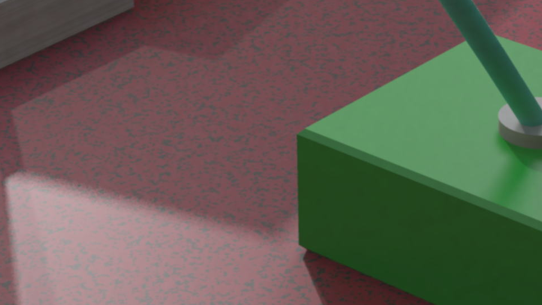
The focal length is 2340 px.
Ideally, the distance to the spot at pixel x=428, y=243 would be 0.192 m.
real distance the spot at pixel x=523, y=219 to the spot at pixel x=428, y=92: 0.09 m.
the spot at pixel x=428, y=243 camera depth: 0.757 m.
